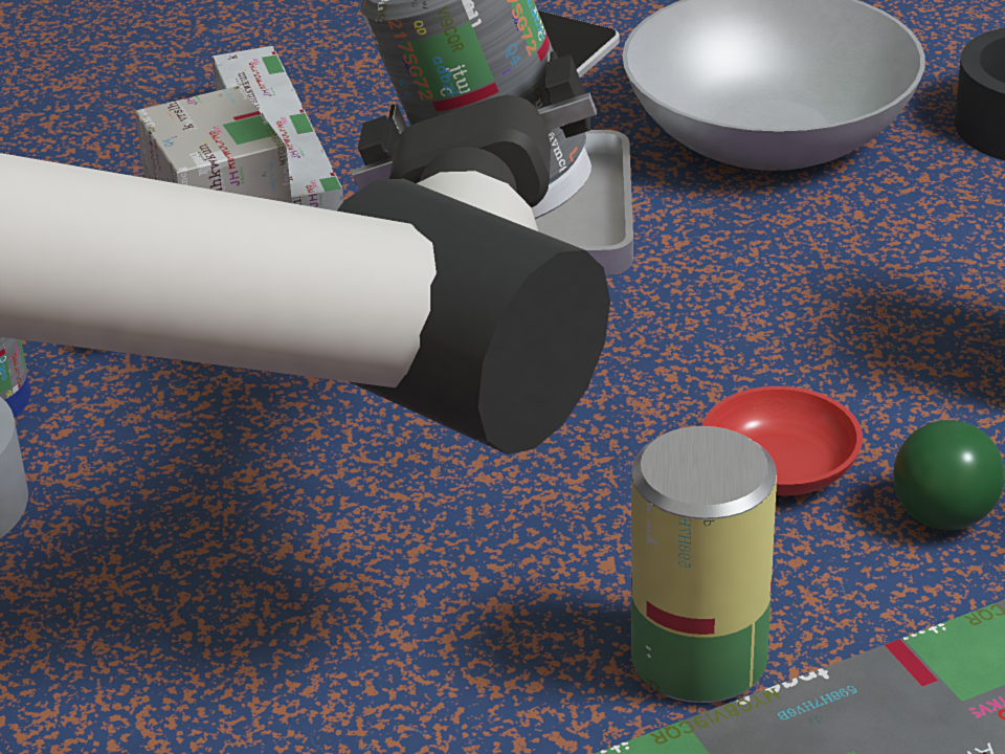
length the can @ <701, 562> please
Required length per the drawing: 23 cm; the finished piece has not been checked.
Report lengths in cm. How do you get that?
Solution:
Distance ≈ 108.9 cm
Edge pixels: (704, 426), (704, 702)
Size in the image = 702 − 426 = 276 px
Focal length ≈ 2320 px
Physical size = distance × size in the image ÷ focal length = 108.9 × 276 ÷ 2320 = 13.0 cm
